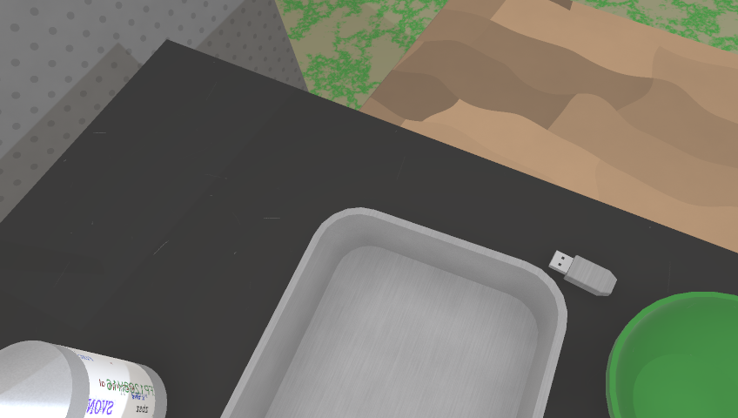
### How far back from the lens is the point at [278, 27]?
77.8 cm

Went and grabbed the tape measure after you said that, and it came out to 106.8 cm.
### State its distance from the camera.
106.8 cm

